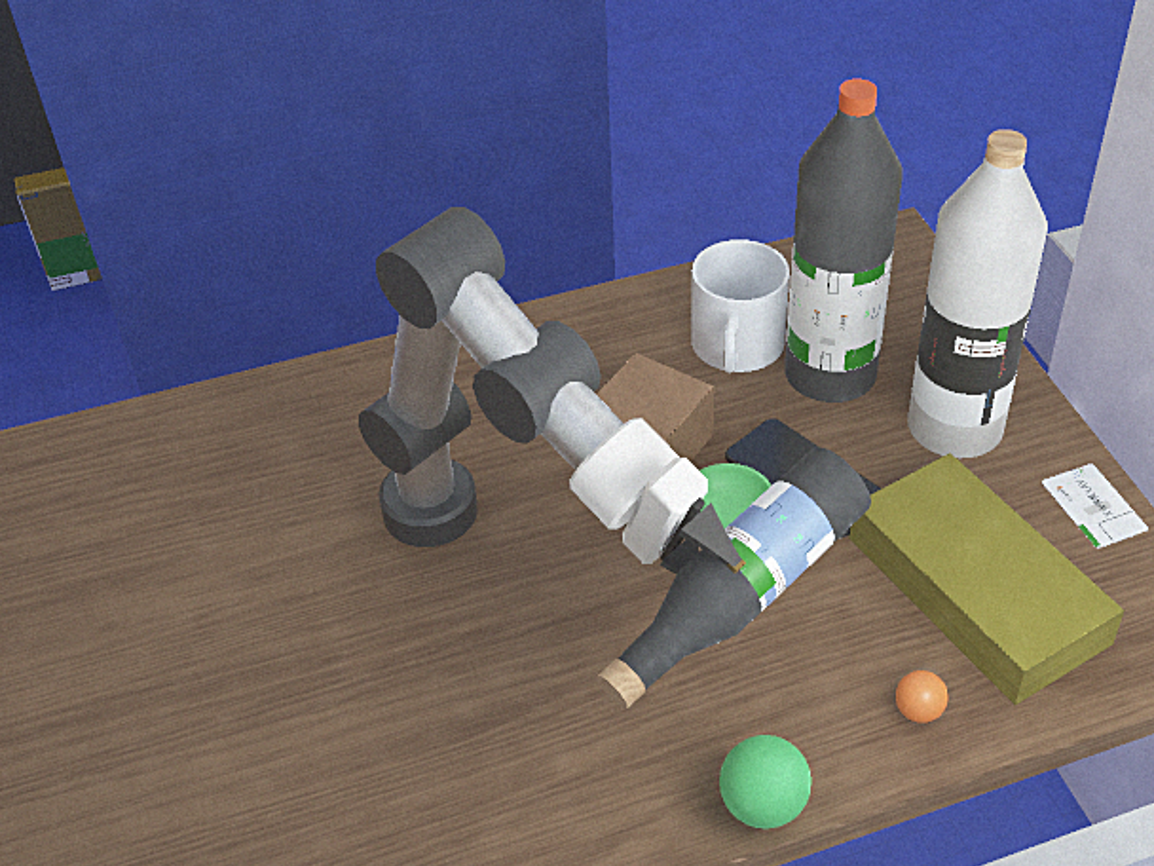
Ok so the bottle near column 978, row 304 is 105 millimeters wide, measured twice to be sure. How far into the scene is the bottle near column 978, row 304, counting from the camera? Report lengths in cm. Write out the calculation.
Real span ~ 10.5 cm, as given
Endpoints: (929, 285), (1031, 301)
Span in the image = sqrt((1031 - 929)**2 + (301 - 285)**2) = 103 px
Focal length ~ 1570 px
Distance from the camera = focal length * real span / span in the image = 1570 * 10.5 / 103 = 160.0 cm
